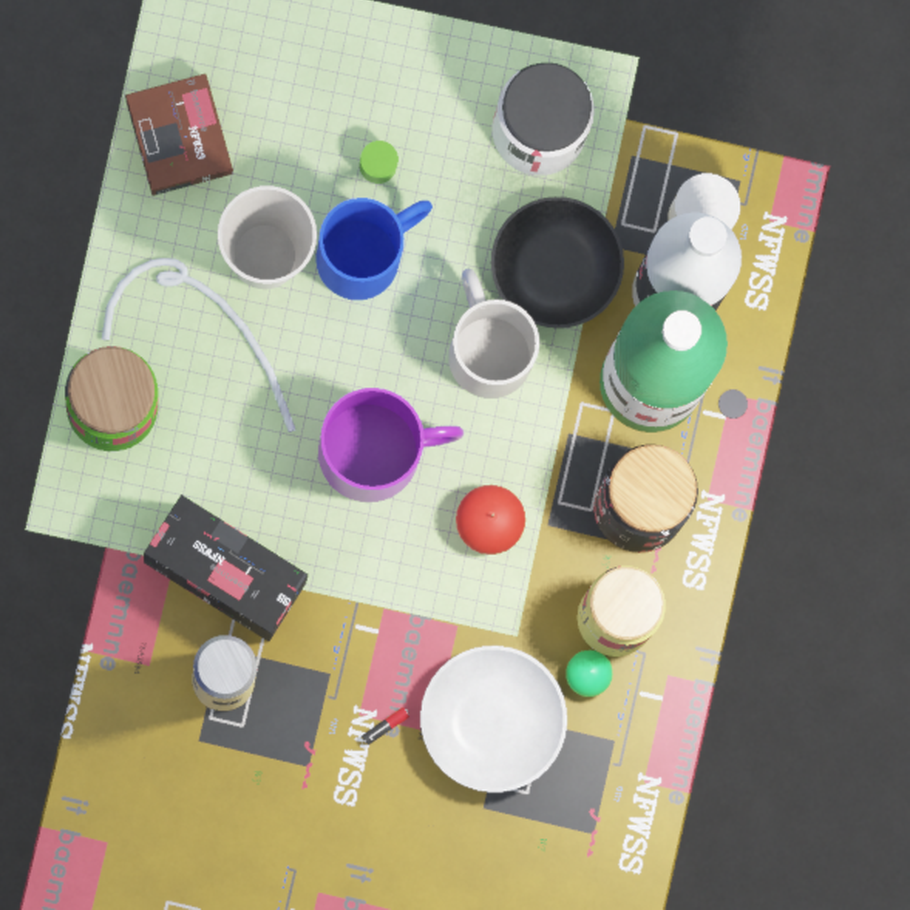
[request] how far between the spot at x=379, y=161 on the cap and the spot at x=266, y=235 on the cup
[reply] 12 cm.
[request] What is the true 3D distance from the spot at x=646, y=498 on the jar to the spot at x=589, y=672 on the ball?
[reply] 18 cm.
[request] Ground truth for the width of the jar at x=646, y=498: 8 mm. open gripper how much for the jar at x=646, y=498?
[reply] About 8 cm, going by the photo. Is 8 mm a typo?
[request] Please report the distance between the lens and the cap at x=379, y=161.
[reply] 514 cm.
